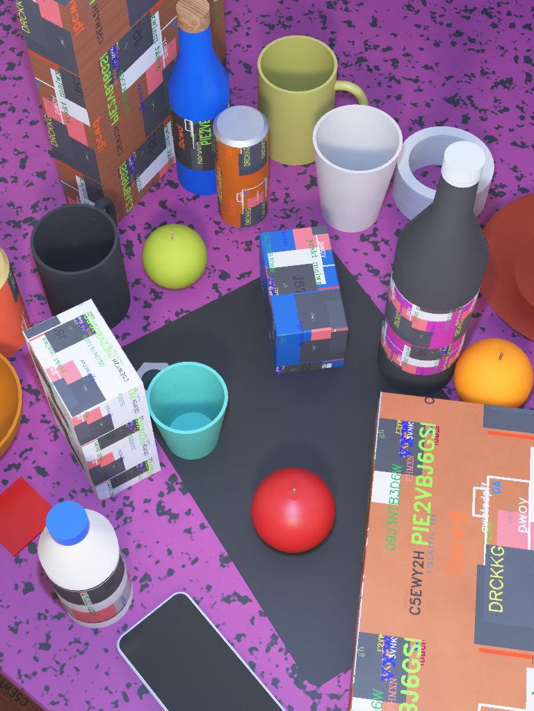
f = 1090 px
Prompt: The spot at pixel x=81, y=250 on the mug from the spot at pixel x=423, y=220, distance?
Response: Approx. 37.7 cm.

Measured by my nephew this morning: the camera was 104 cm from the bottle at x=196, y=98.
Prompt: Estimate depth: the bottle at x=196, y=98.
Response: 104 cm.

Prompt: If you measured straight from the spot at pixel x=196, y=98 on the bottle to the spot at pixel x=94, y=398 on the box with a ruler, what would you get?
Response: Approx. 34.2 cm.

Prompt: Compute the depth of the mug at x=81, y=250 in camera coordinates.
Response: Approx. 108.4 cm.

